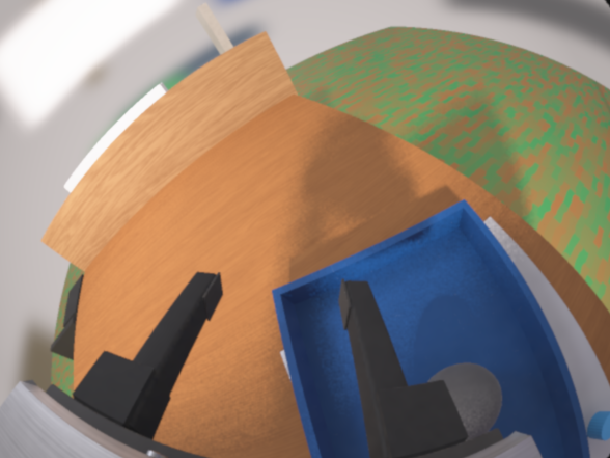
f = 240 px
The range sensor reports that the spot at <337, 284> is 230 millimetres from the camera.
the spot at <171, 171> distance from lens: 569 millimetres
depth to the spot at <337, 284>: 230 millimetres
